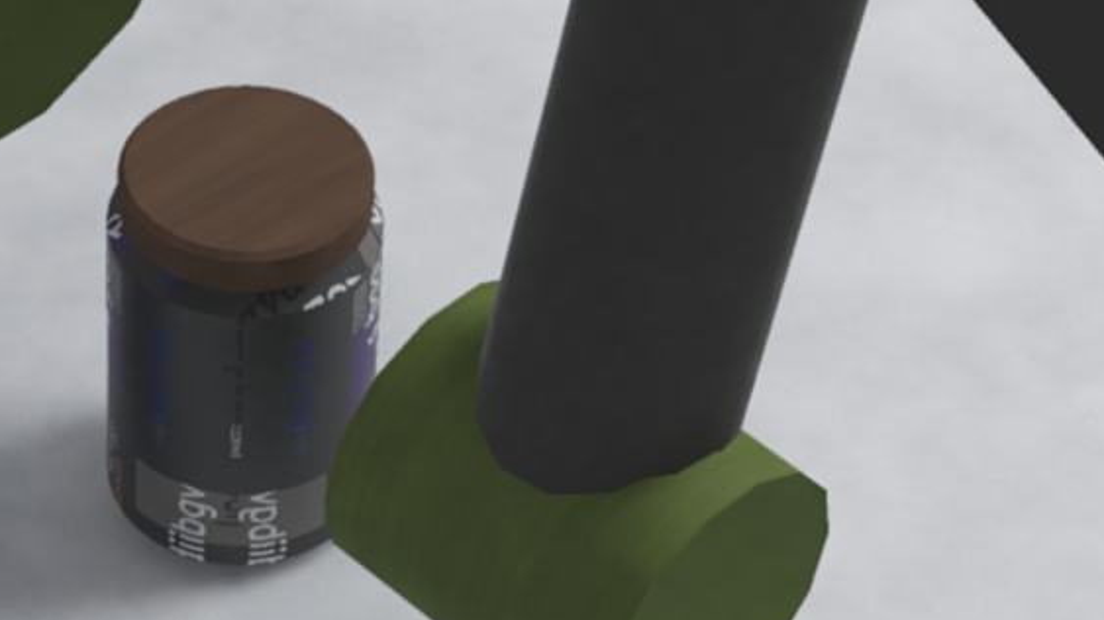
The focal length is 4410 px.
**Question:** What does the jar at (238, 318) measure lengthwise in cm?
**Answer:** 13.7

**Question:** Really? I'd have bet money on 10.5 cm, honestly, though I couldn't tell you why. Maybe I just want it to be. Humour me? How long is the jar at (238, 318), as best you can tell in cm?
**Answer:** 13.7

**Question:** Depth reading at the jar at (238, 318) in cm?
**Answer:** 117.3

